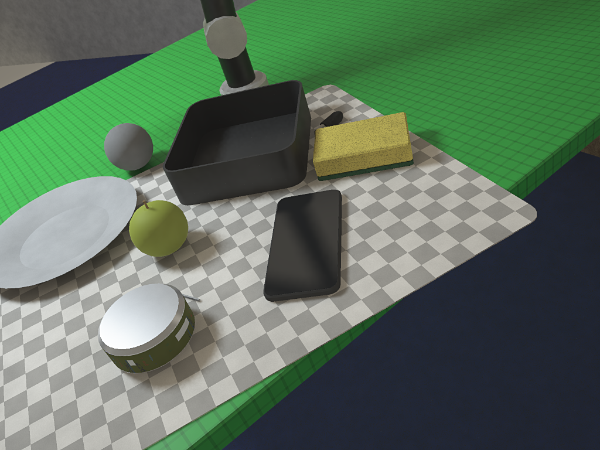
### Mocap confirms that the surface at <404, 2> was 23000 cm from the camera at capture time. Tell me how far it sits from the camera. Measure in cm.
Roughly 102.3 cm. The 23000 cm figure must have the wrong number or unit.

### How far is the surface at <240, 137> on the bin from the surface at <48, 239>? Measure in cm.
Looks like 28.8 cm.

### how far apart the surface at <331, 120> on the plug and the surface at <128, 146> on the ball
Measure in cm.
About 27.8 cm apart.

